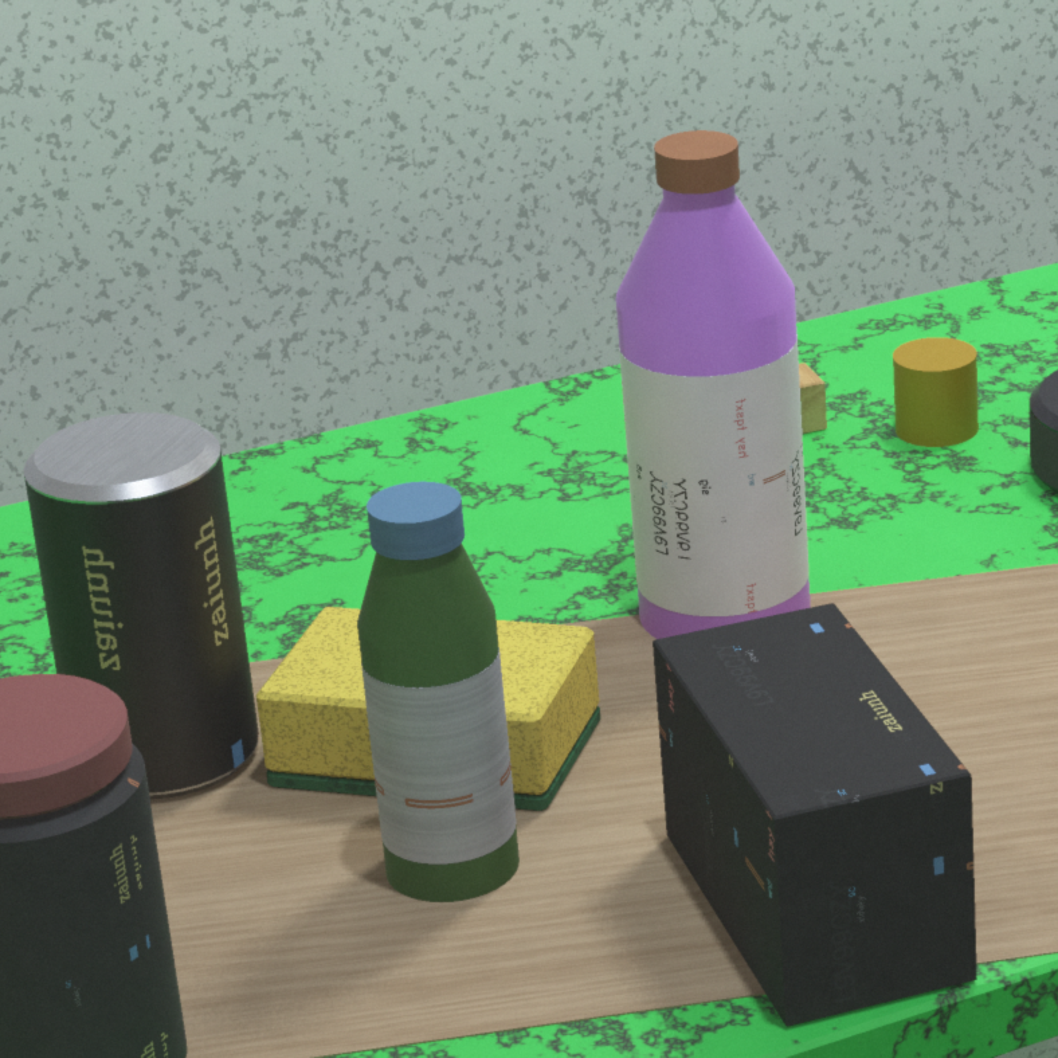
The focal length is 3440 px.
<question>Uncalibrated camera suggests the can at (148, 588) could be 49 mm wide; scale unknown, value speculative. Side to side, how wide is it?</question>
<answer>~65 mm.</answer>
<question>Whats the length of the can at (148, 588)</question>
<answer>~134 mm.</answer>
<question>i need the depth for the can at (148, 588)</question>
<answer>~1162 mm.</answer>
